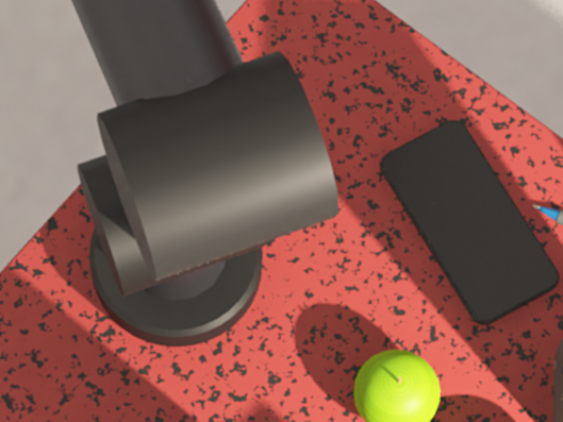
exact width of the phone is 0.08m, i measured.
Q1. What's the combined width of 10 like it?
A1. It works out to 0.8m.

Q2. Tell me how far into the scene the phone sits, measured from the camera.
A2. The range from the camera to the phone is 1.9m.

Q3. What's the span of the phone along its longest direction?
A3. The true length of the phone, not its pixel size, is 0.16m.

